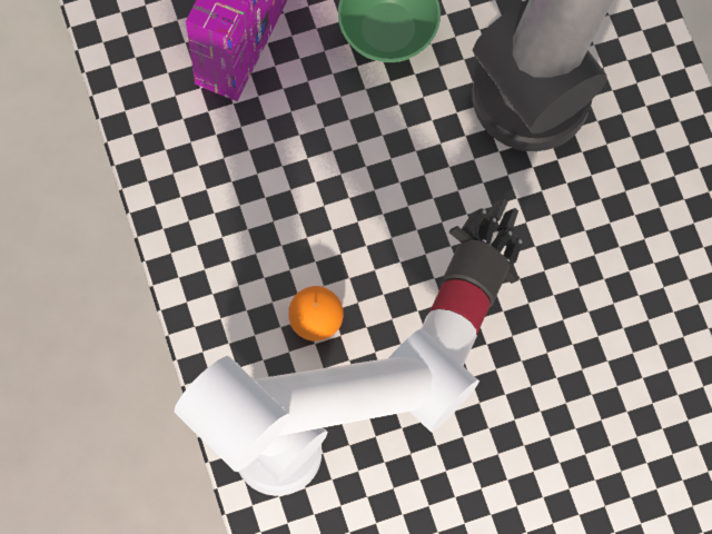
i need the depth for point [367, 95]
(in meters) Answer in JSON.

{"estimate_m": 2.23}

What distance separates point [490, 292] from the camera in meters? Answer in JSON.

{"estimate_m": 2.02}

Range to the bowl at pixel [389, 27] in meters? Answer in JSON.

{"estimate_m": 2.25}

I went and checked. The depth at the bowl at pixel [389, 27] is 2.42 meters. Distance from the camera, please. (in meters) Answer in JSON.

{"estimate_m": 2.42}

